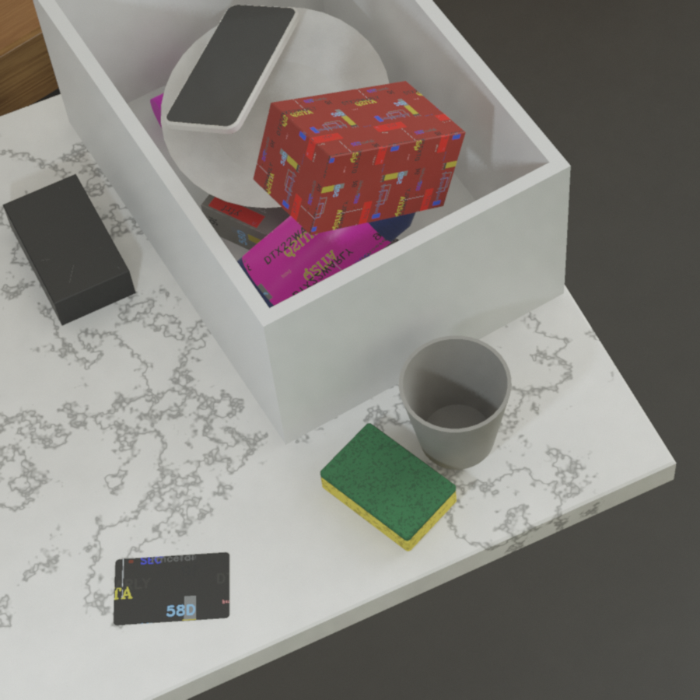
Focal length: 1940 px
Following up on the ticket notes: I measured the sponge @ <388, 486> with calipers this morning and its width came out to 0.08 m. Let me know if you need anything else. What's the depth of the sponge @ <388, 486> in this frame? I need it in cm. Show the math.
Physical size = 8.0 cm (from the question)
Edges: (364, 518), (412, 454)
Apparent size = sqrt((412 - 364)^2 + (518 - 454)^2) = 80 px
Distance = focal length * physical size / apparent size = 1940 * 8.0 / 80 = 194.0 cm
